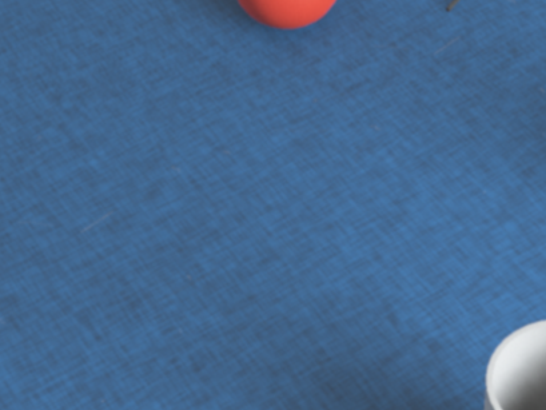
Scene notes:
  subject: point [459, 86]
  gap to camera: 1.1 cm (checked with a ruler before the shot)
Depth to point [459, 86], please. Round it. It looks closer to 1.09 meters, so I'd double-check that 1.1 cm.
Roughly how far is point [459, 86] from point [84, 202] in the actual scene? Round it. 0.27 meters
